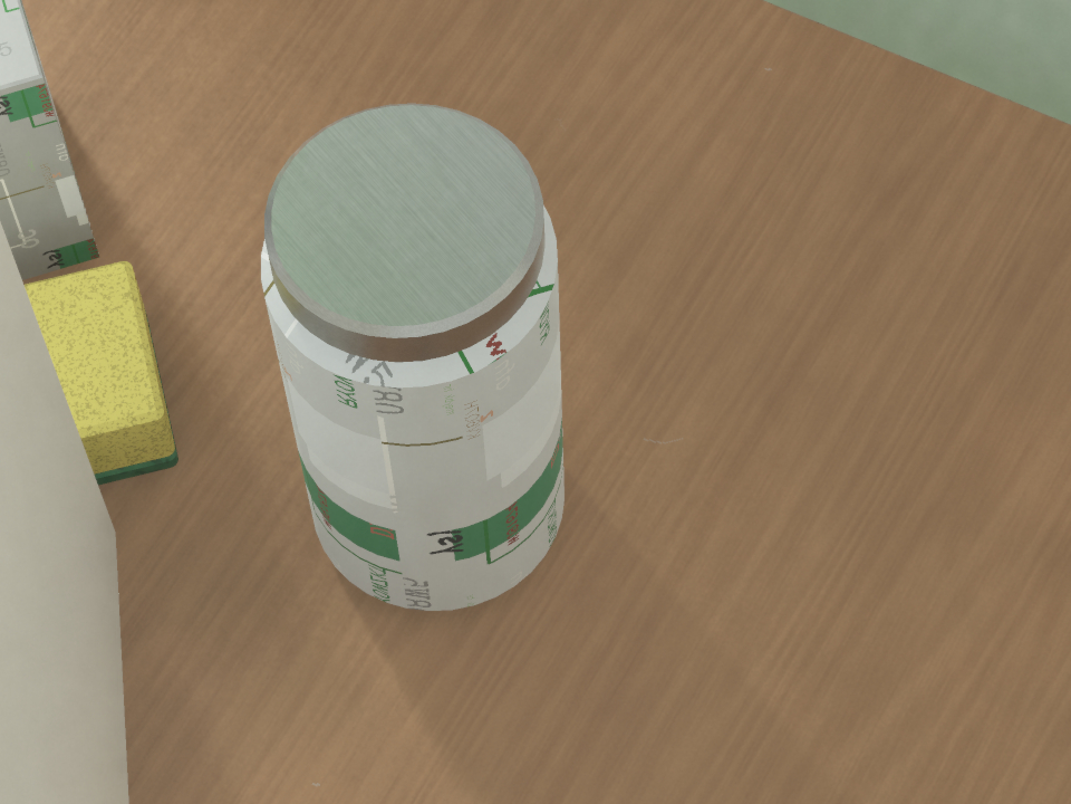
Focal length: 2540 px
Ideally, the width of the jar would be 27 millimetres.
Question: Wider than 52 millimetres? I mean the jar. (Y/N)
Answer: Y.

